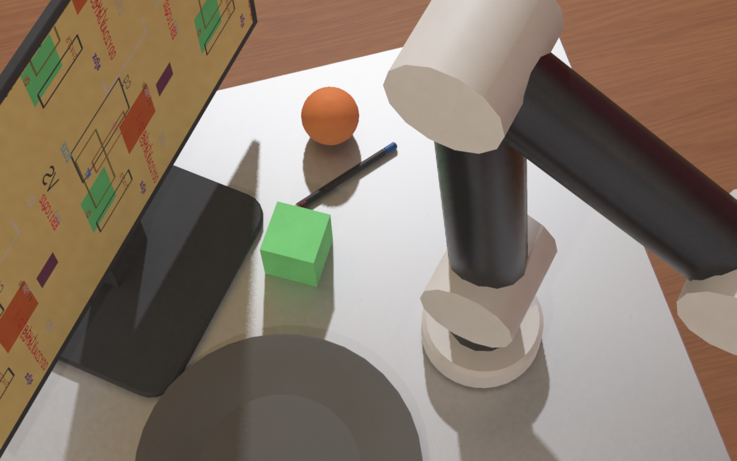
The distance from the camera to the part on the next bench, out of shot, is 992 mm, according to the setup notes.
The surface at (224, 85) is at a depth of 2210 mm.
